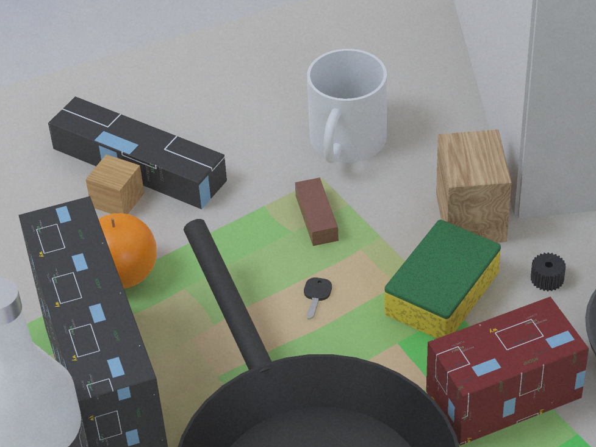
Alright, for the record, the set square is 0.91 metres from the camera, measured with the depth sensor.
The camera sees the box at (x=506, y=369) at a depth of 1.33 metres.
